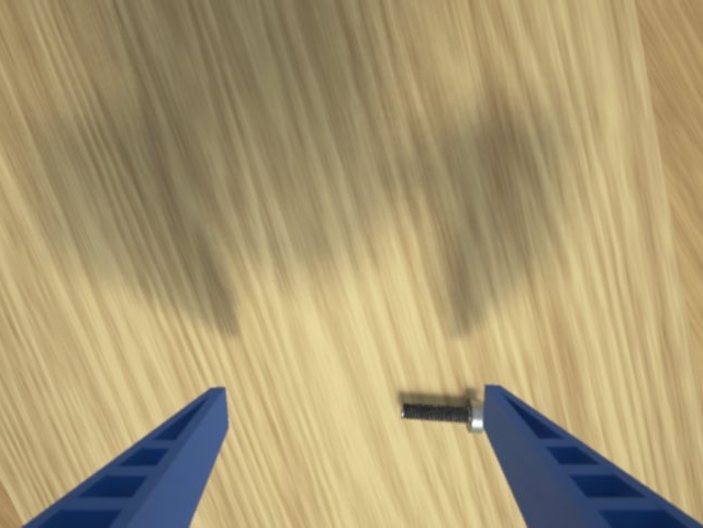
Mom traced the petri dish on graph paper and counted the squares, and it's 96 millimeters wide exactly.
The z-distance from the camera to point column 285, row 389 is 157 millimeters.
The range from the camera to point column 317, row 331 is 152 millimeters.
